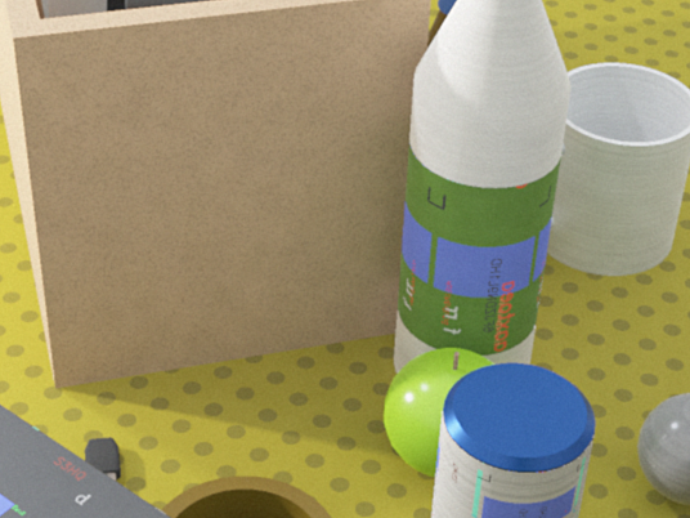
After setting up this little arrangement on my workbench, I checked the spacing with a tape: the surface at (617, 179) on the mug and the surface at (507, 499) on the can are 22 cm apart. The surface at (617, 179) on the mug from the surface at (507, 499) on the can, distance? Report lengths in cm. It comes to 22 cm.
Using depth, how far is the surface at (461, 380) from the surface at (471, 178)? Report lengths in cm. I get 8.5 cm.
